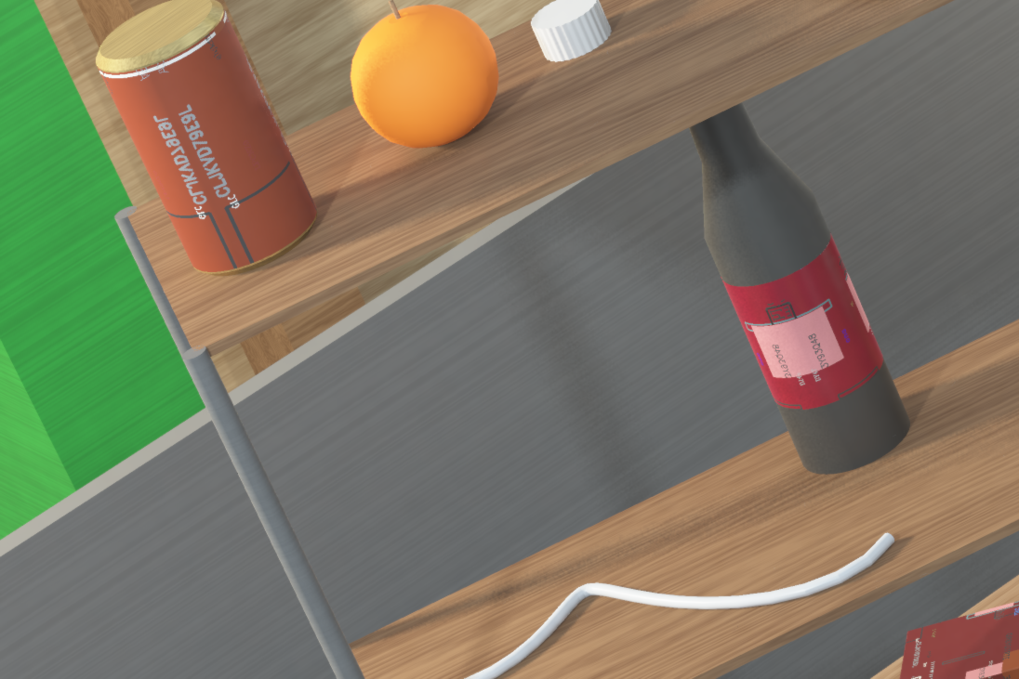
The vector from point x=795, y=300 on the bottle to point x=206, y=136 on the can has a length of 0.34 meters.
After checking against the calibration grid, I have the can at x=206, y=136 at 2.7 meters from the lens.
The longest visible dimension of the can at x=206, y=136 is 0.13 meters.
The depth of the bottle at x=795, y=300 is 2.88 meters.
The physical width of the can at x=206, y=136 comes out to 0.06 meters.
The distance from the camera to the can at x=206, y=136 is 2.7 meters.
